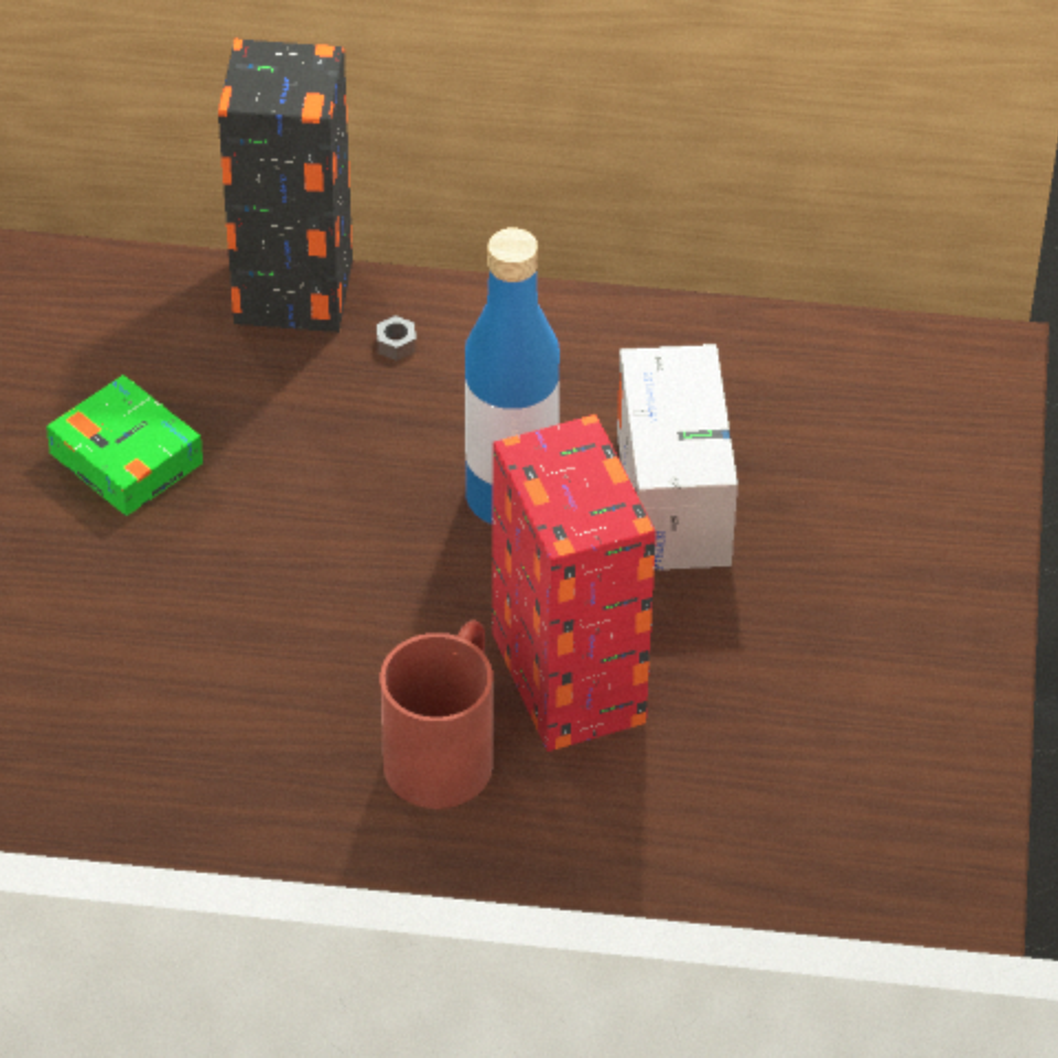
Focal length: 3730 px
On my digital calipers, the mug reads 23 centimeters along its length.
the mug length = 23 centimeters
